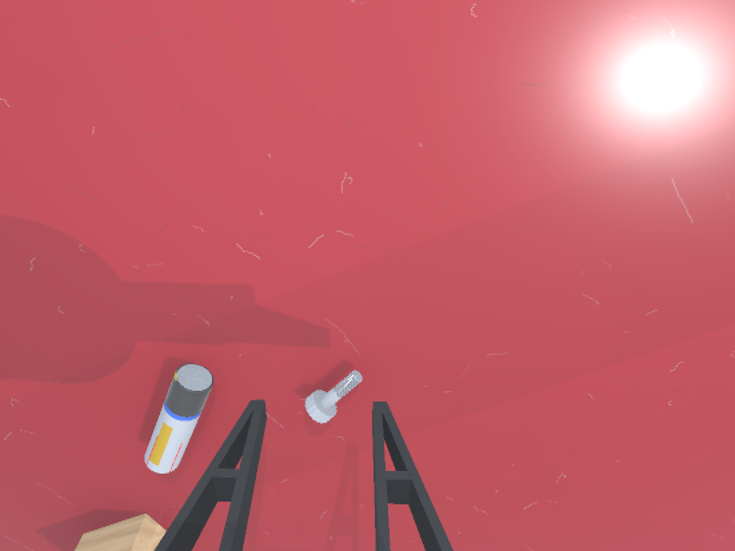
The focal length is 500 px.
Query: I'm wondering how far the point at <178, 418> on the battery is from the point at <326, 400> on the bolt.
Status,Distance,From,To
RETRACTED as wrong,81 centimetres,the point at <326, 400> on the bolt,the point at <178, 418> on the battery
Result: 6 centimetres
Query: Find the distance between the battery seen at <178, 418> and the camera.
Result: 18 centimetres
